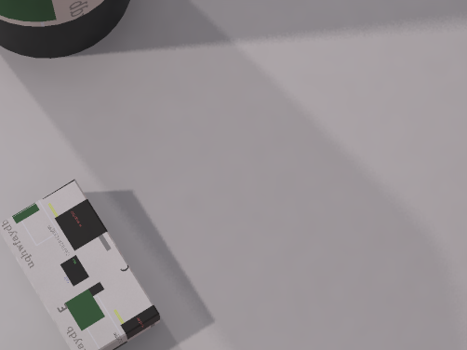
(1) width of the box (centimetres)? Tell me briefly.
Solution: Just about 4.3 centimetres.
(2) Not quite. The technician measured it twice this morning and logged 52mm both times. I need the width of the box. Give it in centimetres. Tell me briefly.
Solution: 5.2 centimetres wide.
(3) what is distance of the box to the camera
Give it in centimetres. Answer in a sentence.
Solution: The camera is 63 centimetres from the box.
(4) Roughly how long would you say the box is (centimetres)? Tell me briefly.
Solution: 9.4 centimetres end to end.
